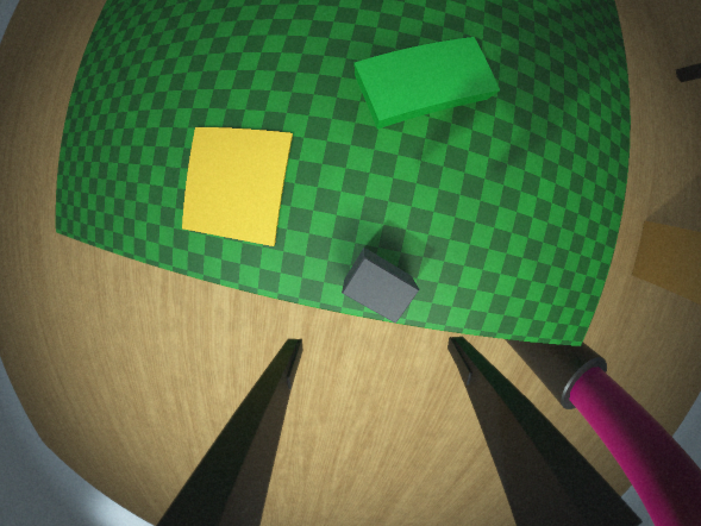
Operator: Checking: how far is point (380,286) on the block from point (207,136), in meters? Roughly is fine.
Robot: 0.21
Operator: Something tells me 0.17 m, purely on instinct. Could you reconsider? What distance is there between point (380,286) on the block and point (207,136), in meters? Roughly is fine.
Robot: 0.21
